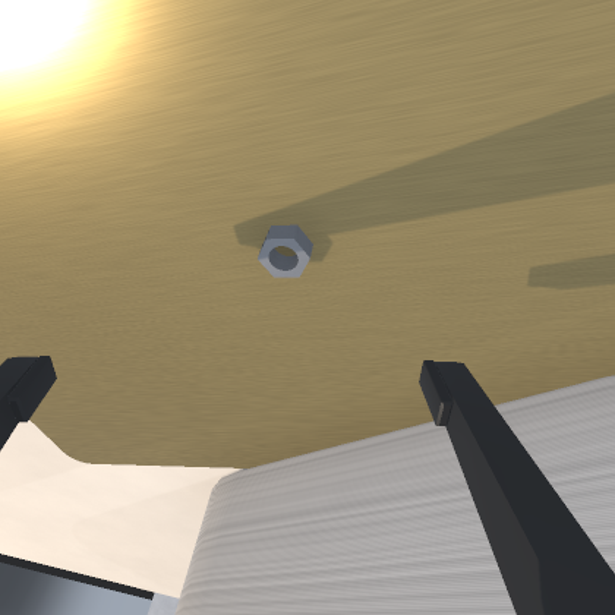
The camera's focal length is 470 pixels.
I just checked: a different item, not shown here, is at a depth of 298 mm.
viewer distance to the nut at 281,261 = 133 mm
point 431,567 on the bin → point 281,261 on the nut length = 104 mm
